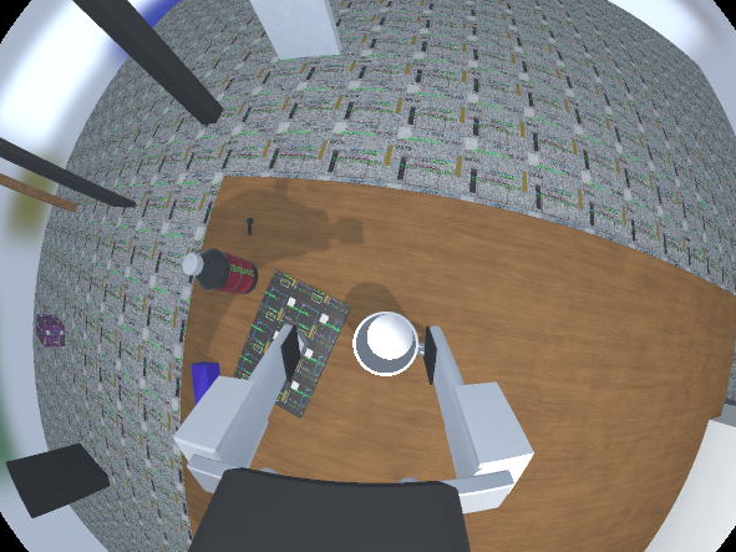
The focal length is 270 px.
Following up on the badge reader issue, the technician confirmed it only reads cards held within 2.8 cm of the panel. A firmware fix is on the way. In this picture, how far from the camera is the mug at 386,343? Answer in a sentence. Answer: It's 40.5 cm away.
